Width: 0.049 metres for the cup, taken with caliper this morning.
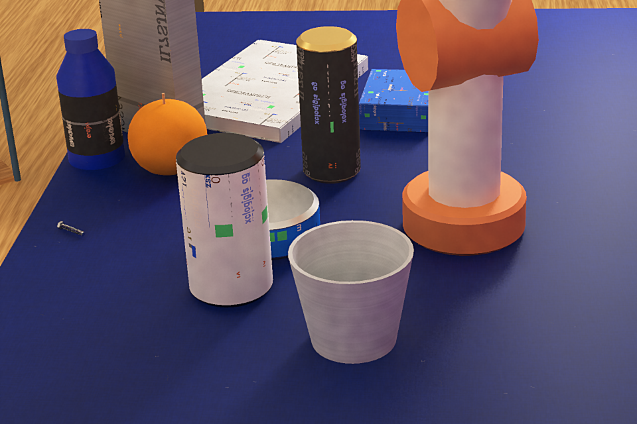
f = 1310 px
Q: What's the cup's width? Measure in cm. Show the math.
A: Actual size ~ 4.9 cm, as given
There's nothing to calculate: the width is 4.9 cm.
